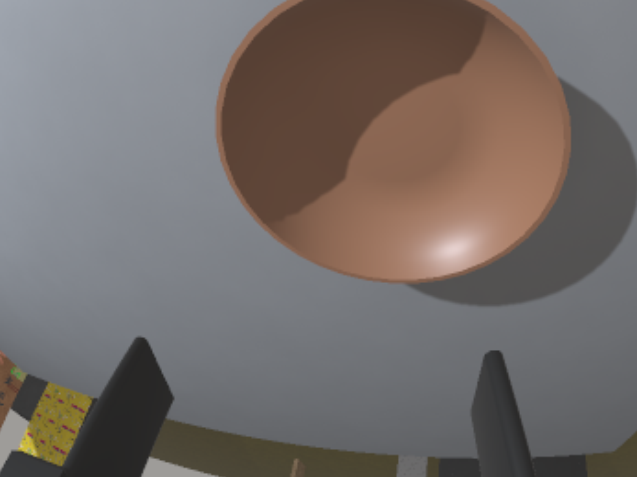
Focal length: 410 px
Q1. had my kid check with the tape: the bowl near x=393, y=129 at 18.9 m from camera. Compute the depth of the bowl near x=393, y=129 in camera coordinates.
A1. Roughly 18.9 centimeters. The 18.9 m figure must have the wrong number or unit.

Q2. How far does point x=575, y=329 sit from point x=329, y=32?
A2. 26.6 centimeters.

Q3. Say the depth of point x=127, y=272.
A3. 33.9 centimeters.

